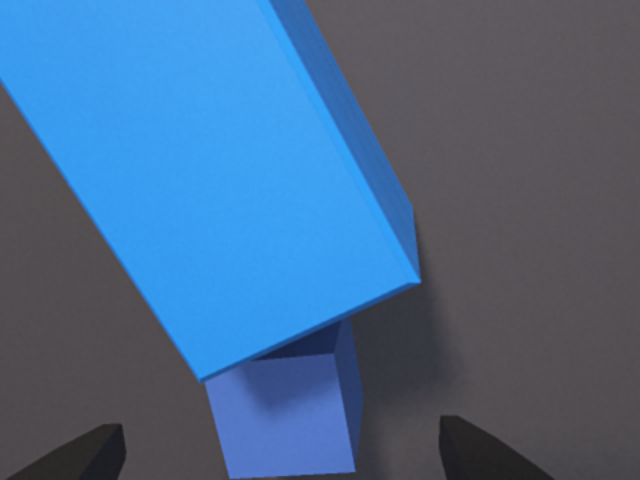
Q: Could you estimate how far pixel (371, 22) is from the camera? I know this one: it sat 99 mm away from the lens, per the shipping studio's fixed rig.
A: 99 mm
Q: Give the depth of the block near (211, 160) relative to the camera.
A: 65 mm
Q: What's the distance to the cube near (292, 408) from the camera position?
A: 97 mm
